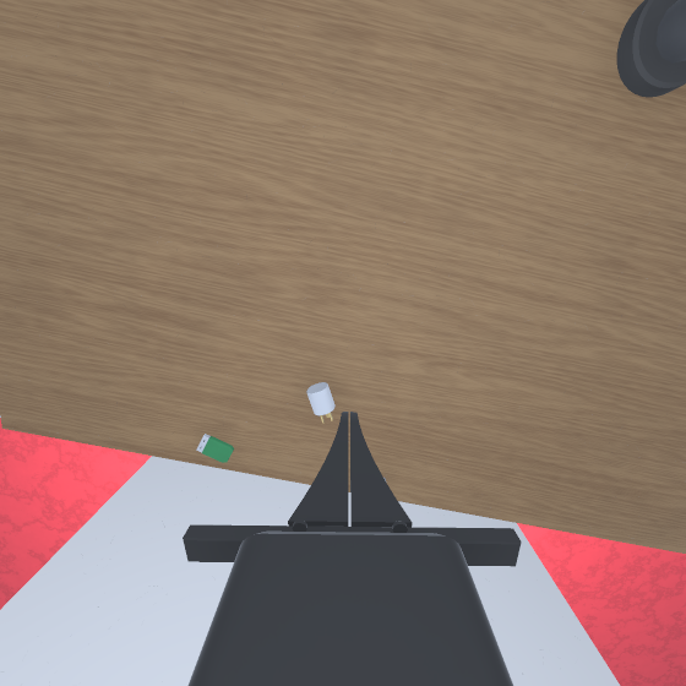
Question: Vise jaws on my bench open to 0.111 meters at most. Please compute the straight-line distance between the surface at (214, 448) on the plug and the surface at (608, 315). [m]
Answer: 0.572

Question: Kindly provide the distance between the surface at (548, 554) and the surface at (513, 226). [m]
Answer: 1.959

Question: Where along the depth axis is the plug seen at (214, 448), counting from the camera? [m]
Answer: 0.426

